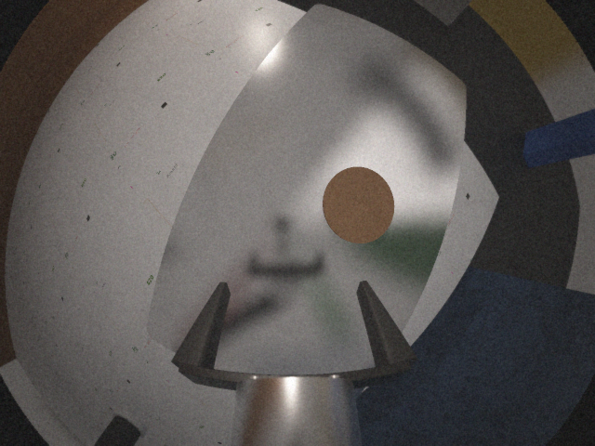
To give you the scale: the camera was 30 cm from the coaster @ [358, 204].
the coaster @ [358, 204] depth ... 30 cm
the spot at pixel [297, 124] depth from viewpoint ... 29.9 cm
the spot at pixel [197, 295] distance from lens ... 28.8 cm
